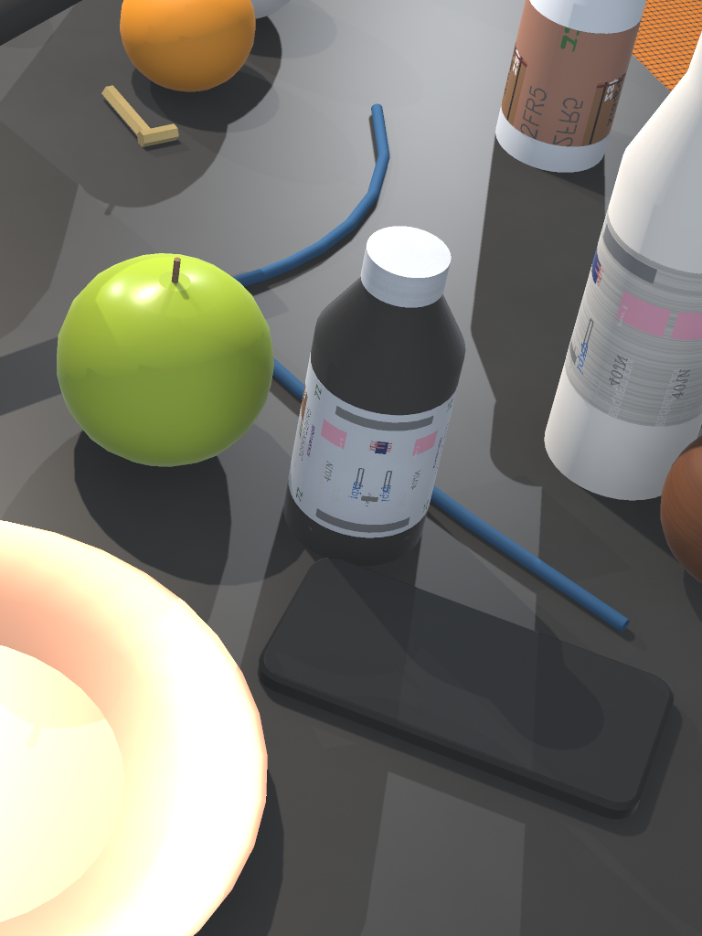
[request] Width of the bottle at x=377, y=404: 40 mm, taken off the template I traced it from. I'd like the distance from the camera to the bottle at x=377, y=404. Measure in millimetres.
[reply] It's 557 mm away.
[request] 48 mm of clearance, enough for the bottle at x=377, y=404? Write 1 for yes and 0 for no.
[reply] 1
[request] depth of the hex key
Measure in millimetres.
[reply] Depth: 736 mm.
